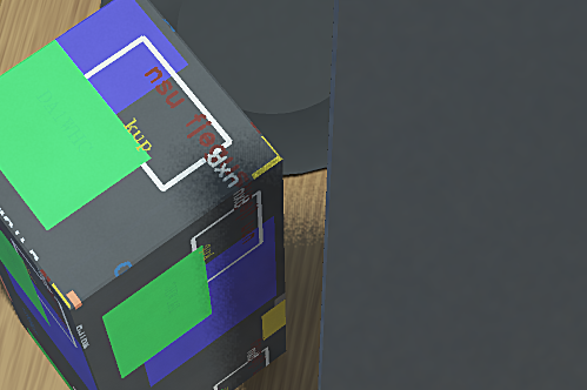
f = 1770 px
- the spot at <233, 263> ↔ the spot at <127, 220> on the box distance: 62 millimetres
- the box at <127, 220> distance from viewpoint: 497 millimetres
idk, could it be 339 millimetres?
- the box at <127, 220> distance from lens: 497 millimetres
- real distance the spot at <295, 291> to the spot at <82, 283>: 207 millimetres
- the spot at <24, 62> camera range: 516 millimetres
